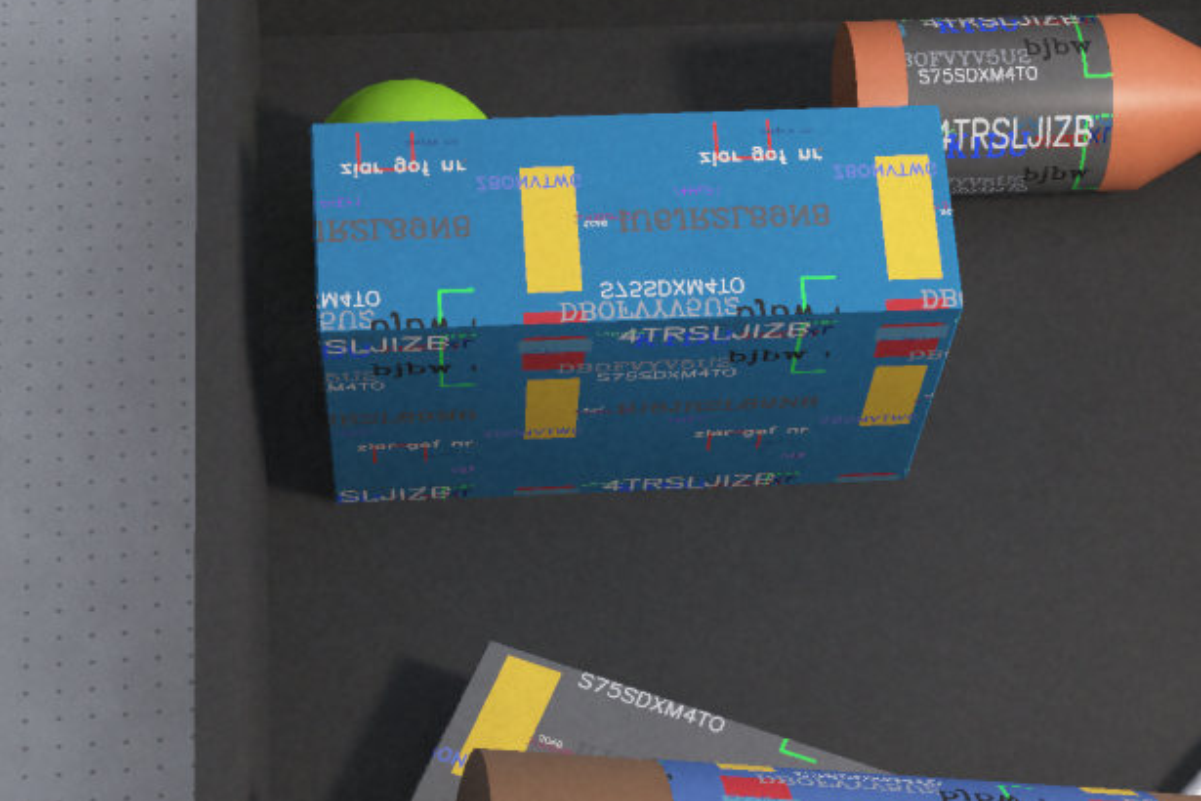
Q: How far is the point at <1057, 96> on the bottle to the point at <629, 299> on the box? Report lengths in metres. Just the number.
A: 0.194
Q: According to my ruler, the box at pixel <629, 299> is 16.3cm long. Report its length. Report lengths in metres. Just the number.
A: 0.163
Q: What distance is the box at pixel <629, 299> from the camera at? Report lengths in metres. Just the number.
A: 0.741
